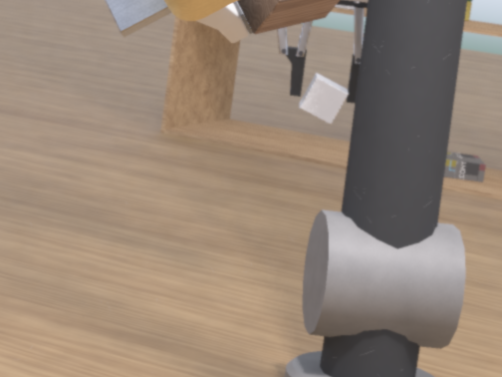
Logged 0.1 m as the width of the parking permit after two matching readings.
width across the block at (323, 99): 0.03 m
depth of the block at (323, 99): 1.32 m
